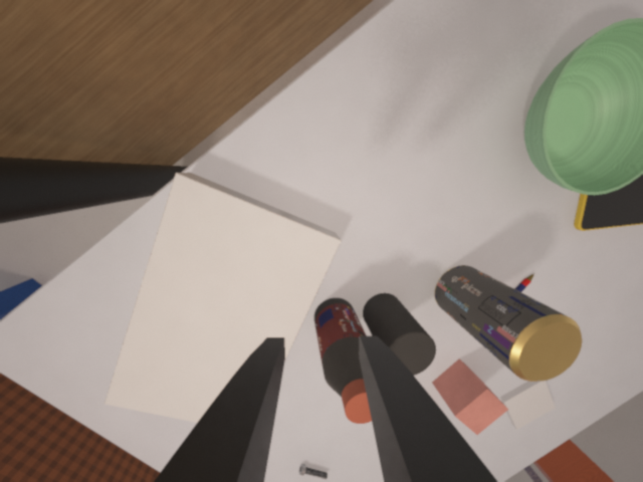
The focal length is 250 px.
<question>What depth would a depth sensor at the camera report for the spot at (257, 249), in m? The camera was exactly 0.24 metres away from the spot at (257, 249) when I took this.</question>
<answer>0.24 metres</answer>
